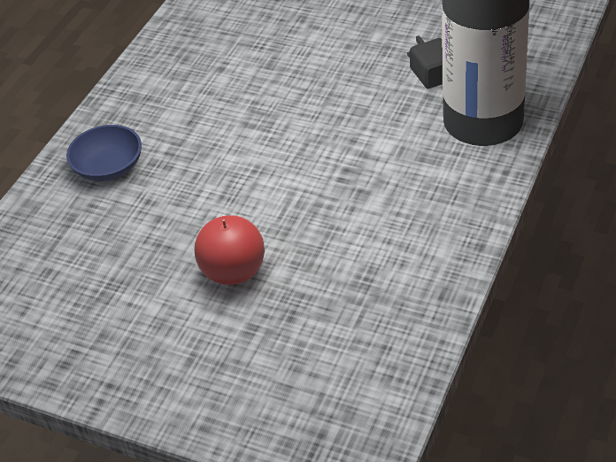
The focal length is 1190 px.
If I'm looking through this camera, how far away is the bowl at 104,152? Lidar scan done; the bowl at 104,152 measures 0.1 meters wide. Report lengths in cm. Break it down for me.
True size = 10.0 cm (given)
Endpoints: (66, 153), (140, 153)
Apparent size = 140 - 66 = 74 px
Depth = focal length × true size / apparent size = 1190 × 10.0 / 74 = 160.8 cm
